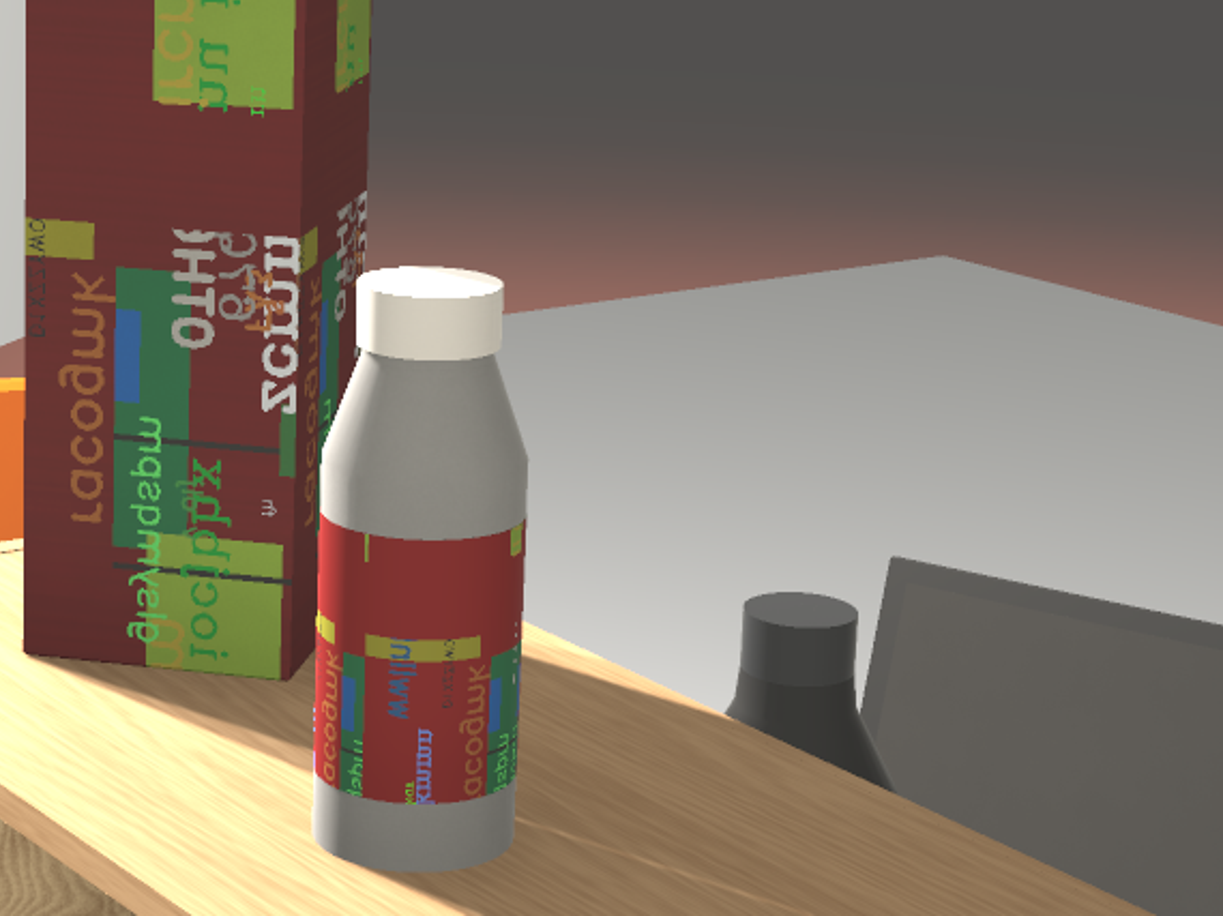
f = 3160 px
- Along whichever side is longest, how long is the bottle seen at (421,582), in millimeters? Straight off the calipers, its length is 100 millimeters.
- 100 millimeters end to end.
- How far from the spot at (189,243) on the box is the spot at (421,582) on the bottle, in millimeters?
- I get 112 millimeters.
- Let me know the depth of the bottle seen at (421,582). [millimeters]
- 513 millimeters from the camera.
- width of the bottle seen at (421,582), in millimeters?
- 34 millimeters wide.
